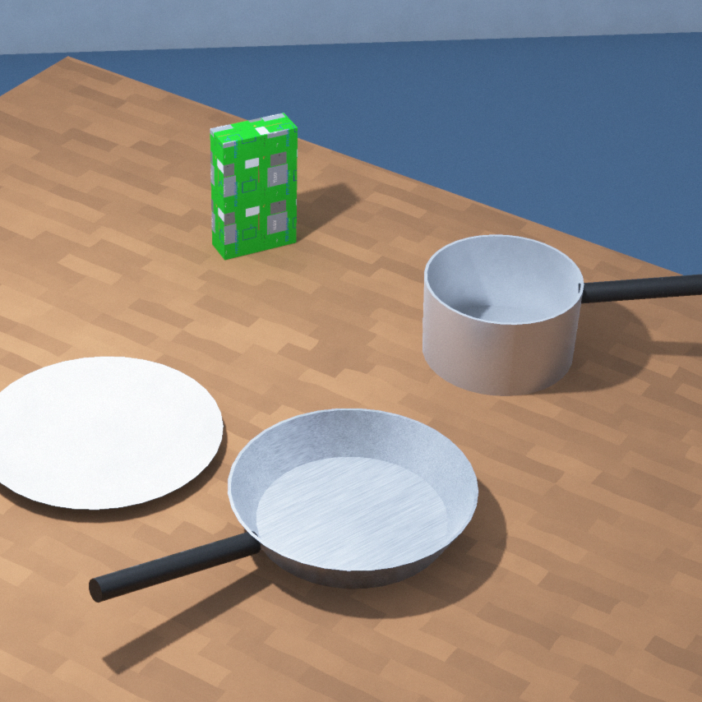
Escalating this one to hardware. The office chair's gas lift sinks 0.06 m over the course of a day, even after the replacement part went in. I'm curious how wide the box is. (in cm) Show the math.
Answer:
Distance ≈ 222.4 cm
Edge pixels: (211, 186), (296, 186)
Size in pixels = 296 - 211 = 85 px
Focal length ≈ 1950 px
Physical size = distance · size in pixels / focal length = 222.4 · 85 / 1950 = 9.7 cm
